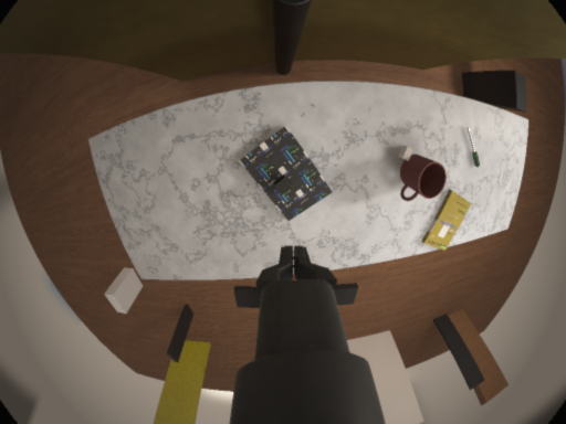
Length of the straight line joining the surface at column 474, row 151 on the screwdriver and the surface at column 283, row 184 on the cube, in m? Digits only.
0.59

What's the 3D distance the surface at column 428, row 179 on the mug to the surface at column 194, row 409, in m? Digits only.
2.65

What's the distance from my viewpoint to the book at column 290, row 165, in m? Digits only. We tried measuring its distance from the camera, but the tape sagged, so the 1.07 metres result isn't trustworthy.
0.45

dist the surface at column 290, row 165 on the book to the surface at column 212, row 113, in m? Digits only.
0.21

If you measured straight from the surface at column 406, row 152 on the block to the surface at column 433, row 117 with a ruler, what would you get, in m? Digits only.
0.14

